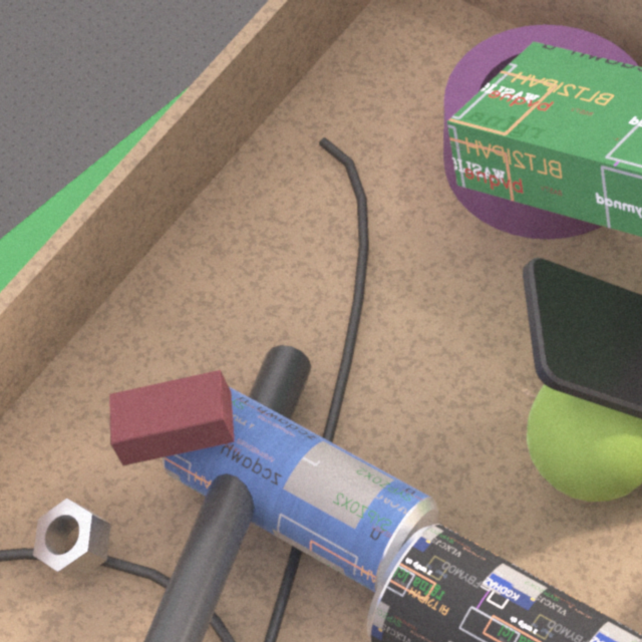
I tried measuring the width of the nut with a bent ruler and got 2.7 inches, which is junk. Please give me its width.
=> 1.6 inches
